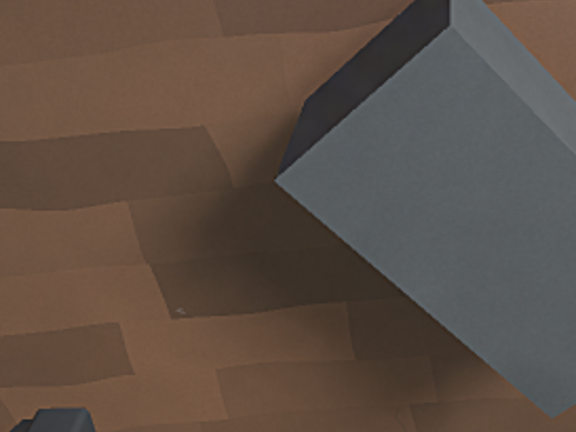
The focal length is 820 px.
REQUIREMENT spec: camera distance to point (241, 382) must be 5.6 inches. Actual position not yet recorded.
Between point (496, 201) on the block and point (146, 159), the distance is 3.5 inches.
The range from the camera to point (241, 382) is 9.4 inches.
